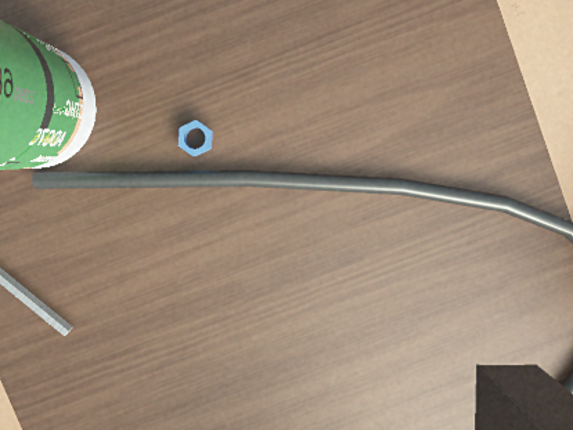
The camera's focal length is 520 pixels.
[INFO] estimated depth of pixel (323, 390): 23.3 cm.
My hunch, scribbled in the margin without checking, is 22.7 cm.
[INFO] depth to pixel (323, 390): 23.3 cm.
